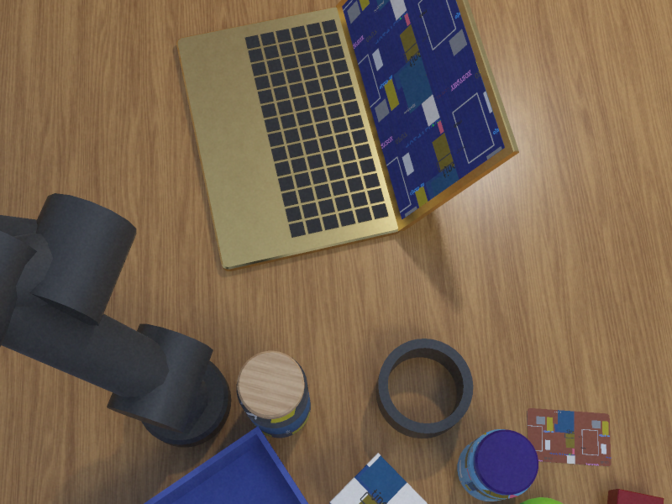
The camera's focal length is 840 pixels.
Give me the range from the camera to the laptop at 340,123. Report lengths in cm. The laptop at 340,123 has a depth from the camera of 97.2 cm.
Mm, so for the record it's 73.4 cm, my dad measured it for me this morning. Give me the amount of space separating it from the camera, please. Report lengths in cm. Measured from the camera, the laptop at 340,123 is 73.4 cm away.
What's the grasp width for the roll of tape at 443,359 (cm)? Width-wise, the roll of tape at 443,359 comes in at 7.5 cm.
